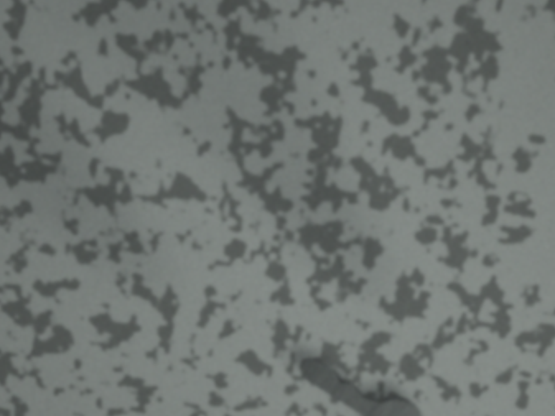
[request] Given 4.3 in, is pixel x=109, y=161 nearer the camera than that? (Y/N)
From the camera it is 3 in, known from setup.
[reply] Y.
